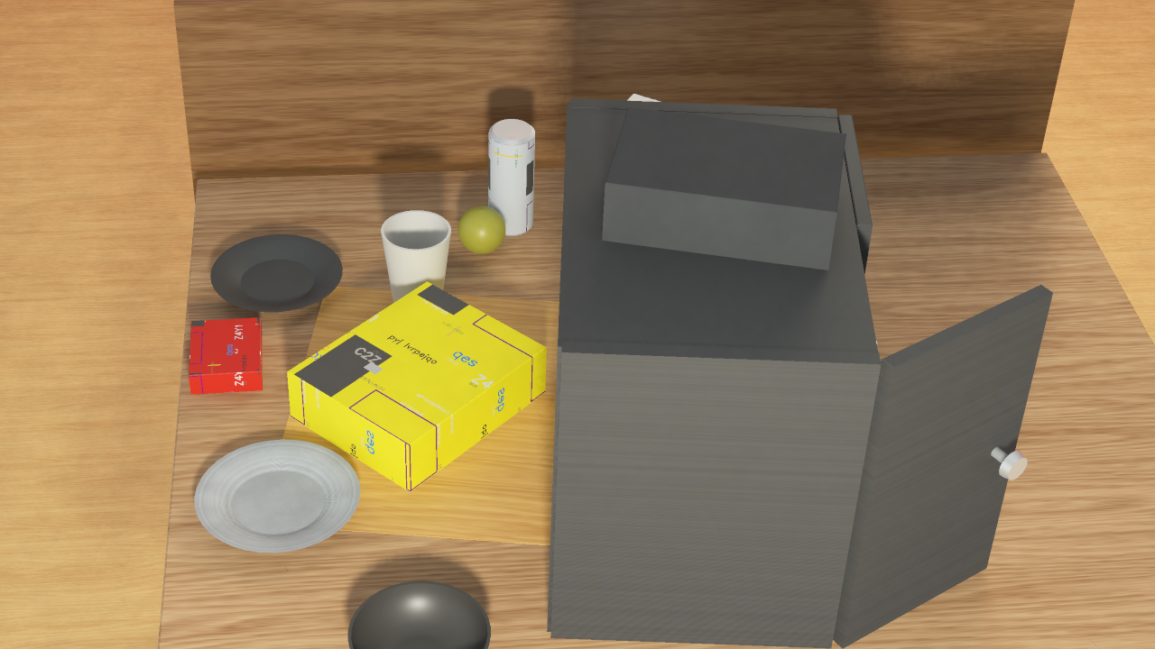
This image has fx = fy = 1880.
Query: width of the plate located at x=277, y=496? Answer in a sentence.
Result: The physical width of the plate located at x=277, y=496 comes out to 0.16m.
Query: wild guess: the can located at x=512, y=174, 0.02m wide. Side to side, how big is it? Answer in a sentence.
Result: The width of the can located at x=512, y=174 is 0.05m.
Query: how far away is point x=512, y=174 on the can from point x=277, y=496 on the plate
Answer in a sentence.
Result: As the crow flies, point x=277, y=496 on the plate to point x=512, y=174 on the can is 0.51m.
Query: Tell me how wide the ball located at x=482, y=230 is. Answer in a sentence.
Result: Edge to edge, the ball located at x=482, y=230 spans 0.05m.
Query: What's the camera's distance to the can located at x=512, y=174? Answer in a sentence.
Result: Seen from the camera, the can located at x=512, y=174 lies at a depth of 2.15m.
